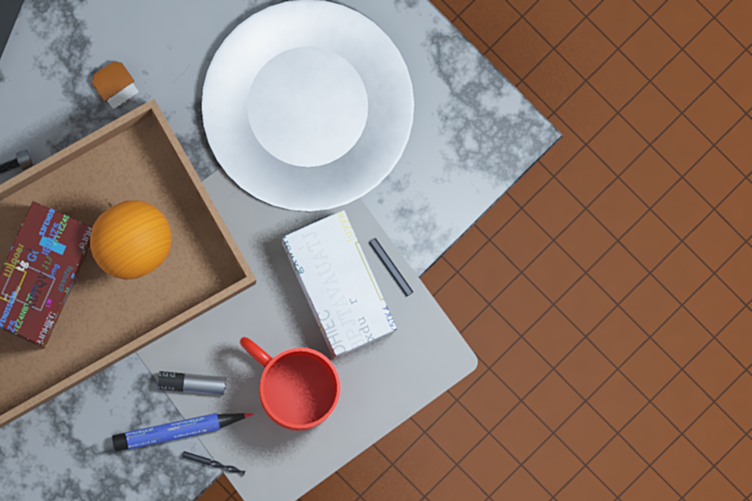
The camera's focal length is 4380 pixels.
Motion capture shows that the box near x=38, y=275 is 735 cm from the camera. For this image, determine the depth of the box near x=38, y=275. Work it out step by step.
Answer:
Distance ≈ 735.0 cm (given)
There's nothing to calculate: the depth is 735.0 cm.
